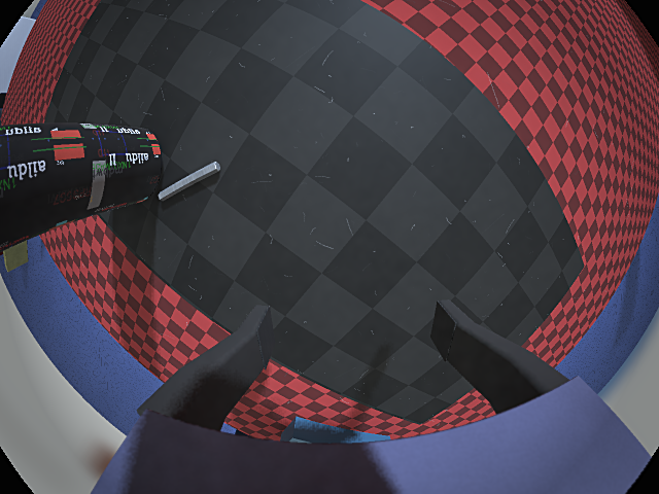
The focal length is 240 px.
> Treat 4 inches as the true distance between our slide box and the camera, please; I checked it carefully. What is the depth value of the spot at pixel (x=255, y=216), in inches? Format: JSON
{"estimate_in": 5.3}
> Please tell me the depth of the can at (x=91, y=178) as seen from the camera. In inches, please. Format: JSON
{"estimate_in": 2.7}
